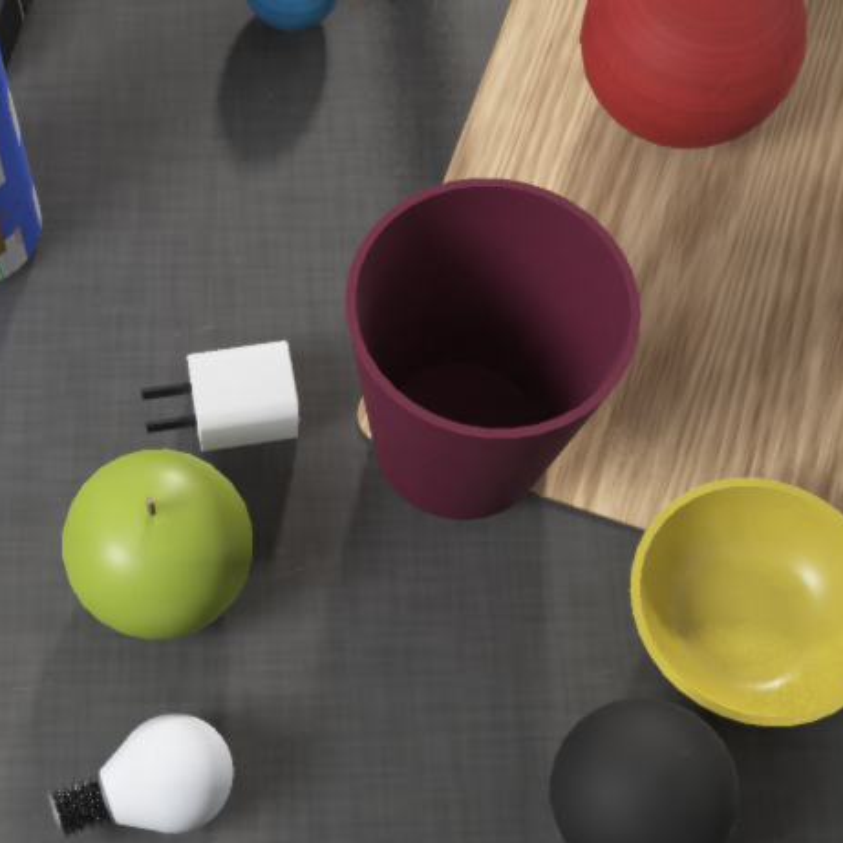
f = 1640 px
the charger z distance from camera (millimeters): 553
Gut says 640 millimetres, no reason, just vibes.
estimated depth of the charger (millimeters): 553
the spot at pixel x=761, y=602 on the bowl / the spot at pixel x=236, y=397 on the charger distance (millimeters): 189
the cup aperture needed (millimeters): 86
